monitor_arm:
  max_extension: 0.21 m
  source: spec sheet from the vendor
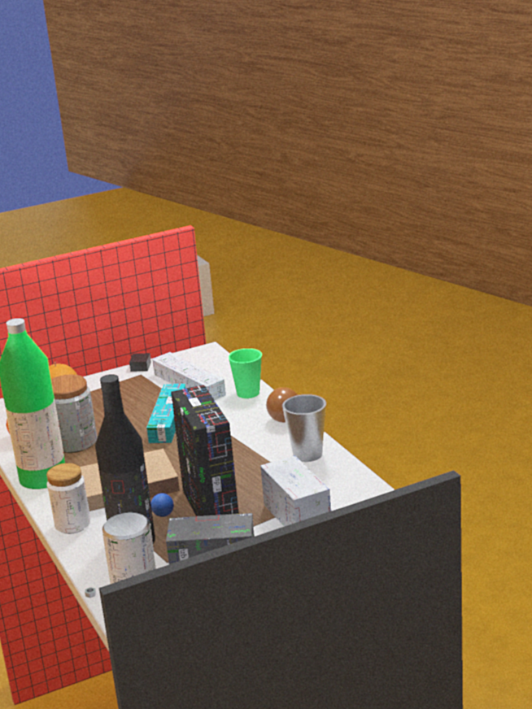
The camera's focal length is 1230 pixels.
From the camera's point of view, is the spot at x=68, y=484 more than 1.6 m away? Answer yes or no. yes
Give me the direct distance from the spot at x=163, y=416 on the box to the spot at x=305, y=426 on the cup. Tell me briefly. They're about 0.32 m apart.
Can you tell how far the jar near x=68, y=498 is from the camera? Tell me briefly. 2.05 m.
